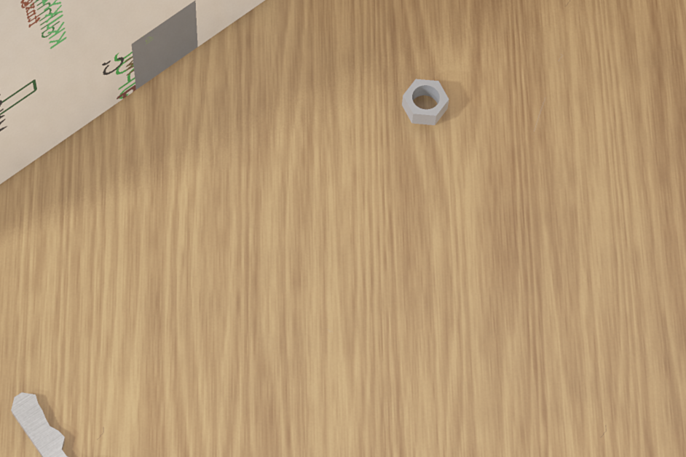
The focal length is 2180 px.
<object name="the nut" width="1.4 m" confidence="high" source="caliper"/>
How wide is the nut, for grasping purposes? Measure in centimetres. I think there's been a mix-up: it looks like 1.4 cm, not 1.4 m.
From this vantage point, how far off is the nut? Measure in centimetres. 70.7 cm
